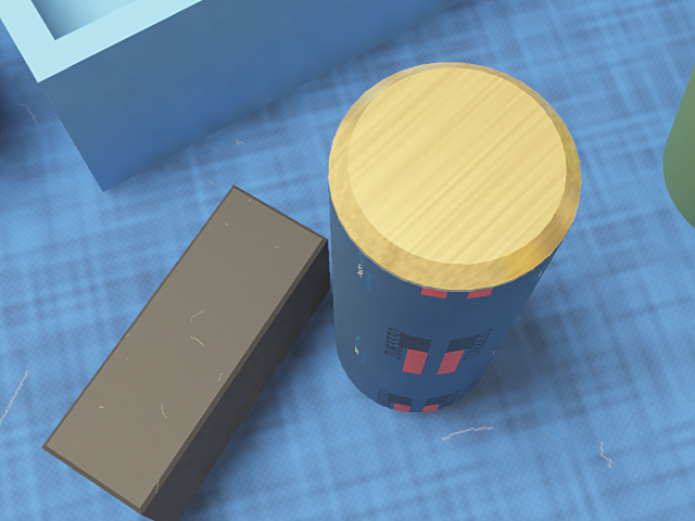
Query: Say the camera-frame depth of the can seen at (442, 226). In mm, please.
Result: 184
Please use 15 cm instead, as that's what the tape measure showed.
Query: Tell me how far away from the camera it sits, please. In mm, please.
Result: 150
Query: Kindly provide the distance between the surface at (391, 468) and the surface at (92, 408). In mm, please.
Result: 81
